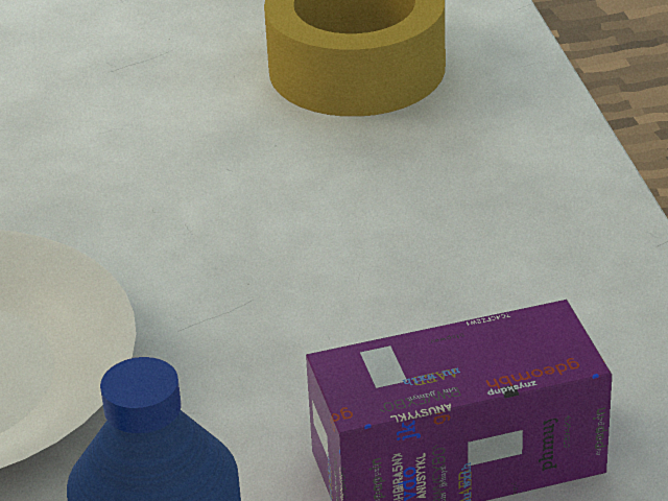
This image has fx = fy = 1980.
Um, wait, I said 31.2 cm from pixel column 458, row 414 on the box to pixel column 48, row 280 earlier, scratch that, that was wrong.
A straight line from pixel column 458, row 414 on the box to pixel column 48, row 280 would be 27.8 cm long.
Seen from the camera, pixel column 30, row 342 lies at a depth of 105.4 cm.
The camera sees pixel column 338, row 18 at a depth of 128.7 cm.
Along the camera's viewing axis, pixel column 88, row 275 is 107.2 cm out.
